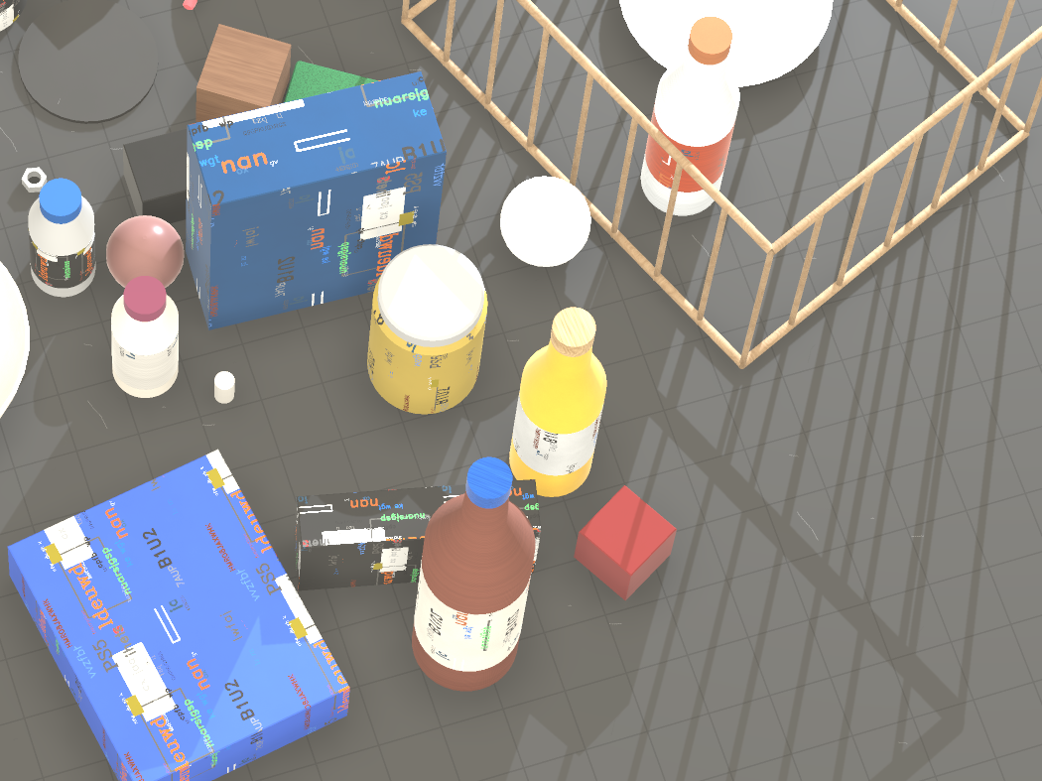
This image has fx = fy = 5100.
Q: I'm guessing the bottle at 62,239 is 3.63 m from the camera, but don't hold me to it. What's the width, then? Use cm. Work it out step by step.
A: Distance from the camera ≈ 365.1 cm
Endpoints: (29, 239), (94, 236)
Size in the image = √((94 − 29)² + (239 − 236)²) = 65 px
True size = distance from the camera × size in the image ÷ focal length = 365.1 × 65 ÷ 5100 = 4.7 cm
